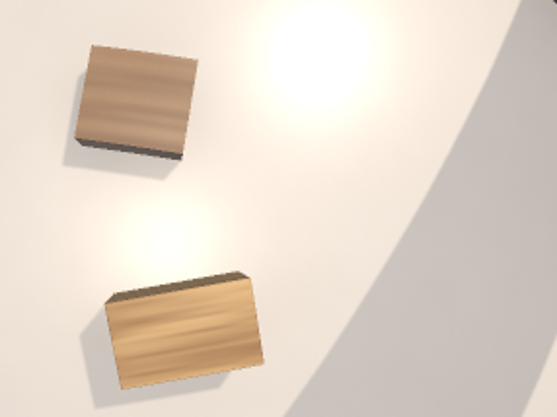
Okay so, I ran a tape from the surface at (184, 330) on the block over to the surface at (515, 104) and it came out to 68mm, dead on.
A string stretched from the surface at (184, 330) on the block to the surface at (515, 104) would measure 68mm.
